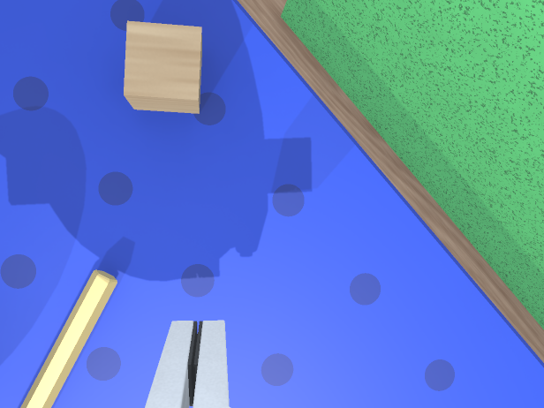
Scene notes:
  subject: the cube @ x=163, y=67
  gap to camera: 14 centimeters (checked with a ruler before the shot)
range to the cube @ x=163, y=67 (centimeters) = 14
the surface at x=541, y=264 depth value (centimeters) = 77
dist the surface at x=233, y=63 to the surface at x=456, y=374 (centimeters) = 13
